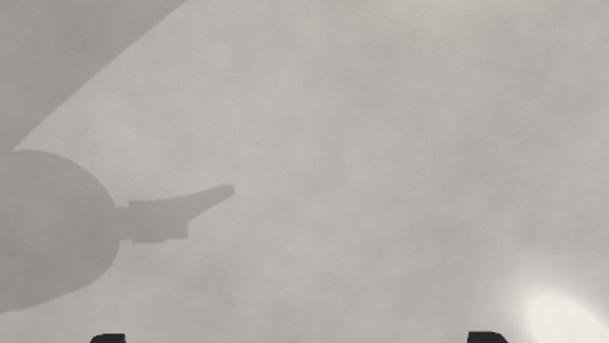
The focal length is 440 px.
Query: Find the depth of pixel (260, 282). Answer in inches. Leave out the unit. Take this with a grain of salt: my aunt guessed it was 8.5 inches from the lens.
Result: 10.1
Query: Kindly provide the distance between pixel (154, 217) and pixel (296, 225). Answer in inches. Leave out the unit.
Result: 3
